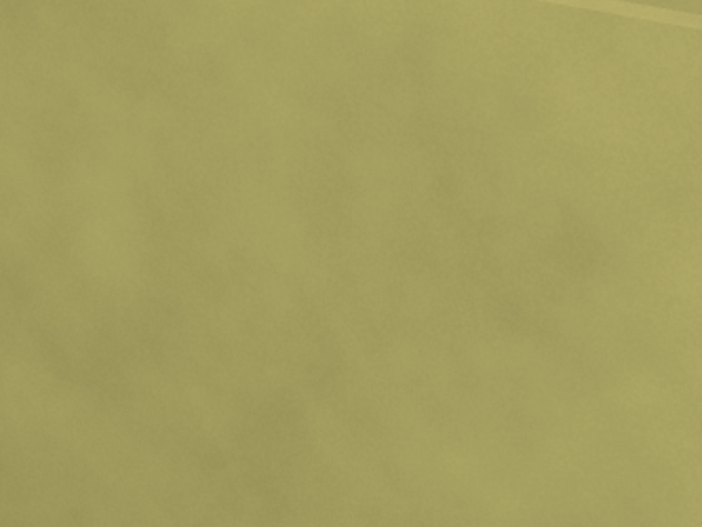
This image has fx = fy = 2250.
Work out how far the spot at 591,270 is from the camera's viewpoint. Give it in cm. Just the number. 44.8
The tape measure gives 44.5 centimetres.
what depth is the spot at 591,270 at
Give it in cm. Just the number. 44.5
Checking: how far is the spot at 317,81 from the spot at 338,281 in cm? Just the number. 4.5
